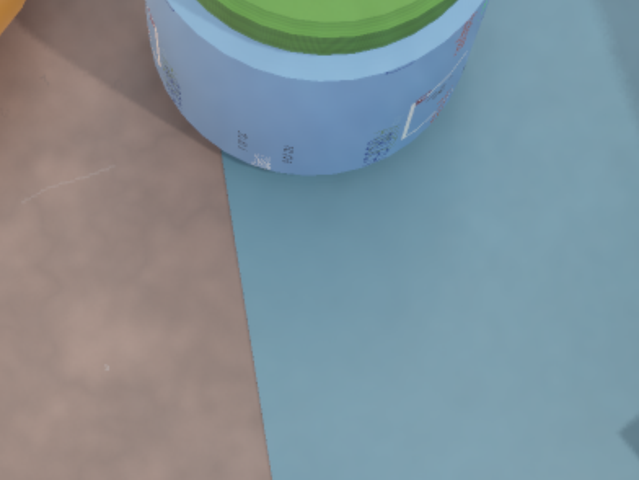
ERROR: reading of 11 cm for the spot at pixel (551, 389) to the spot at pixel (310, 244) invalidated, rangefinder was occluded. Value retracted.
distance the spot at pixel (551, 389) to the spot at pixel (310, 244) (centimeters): 5.5
